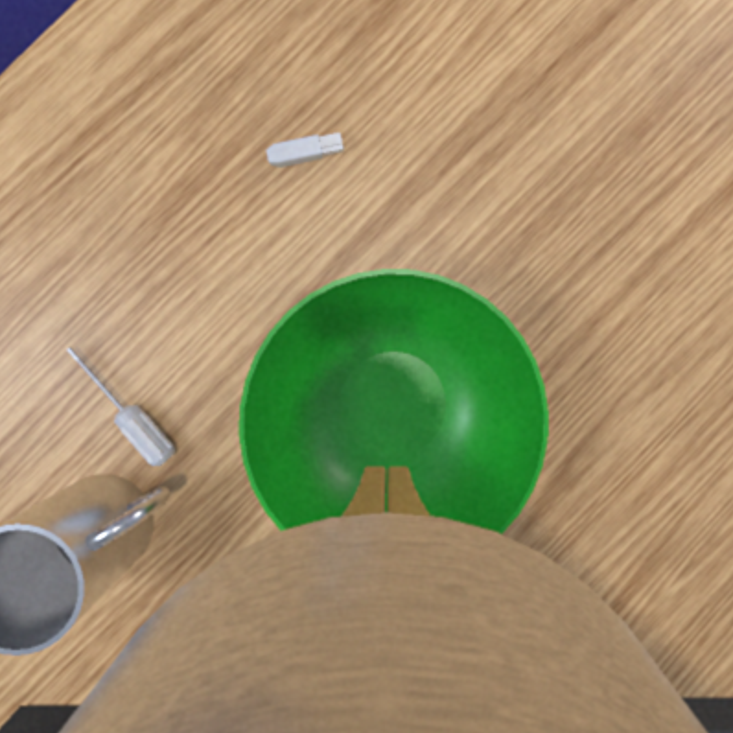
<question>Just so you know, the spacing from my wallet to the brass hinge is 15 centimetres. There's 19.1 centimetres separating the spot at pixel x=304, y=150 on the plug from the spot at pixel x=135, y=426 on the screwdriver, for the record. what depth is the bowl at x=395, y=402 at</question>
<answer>Depth: 32.2 centimetres.</answer>
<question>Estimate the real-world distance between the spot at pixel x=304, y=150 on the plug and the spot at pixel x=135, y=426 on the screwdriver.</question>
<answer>Straight line: 19.1 centimetres.</answer>
